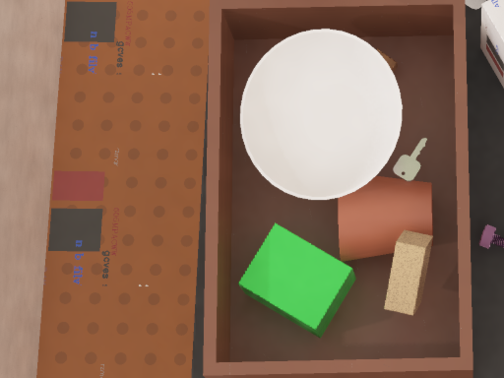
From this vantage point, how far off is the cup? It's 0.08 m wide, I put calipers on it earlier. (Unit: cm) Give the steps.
Physical size ≈ 8.0 cm (as stated)
Opposite edges: (339, 219), (432, 216)
Size in the image = √((432 − 339)² + (219 − 216)²) = 93 px
Focal length ≈ 1990 px
Depth = focal length × physical size ÷ size in the image = 1990 × 8.0 ÷ 93 = 171.2 cm
